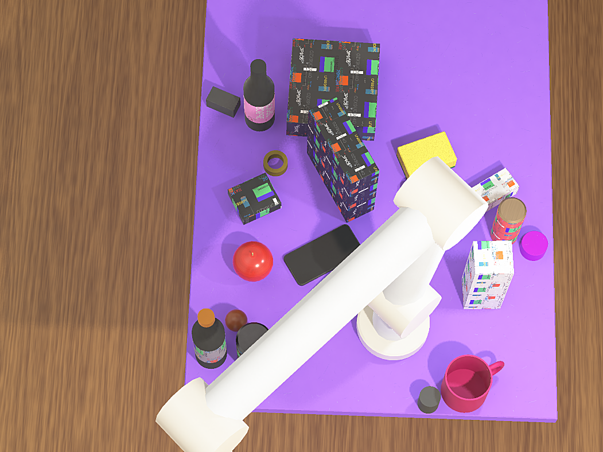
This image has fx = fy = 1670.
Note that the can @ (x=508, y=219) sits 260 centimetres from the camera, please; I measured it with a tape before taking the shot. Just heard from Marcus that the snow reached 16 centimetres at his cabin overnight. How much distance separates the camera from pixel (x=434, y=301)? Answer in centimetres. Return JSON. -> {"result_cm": 248}
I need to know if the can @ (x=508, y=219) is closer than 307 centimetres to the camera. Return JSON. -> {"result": true}
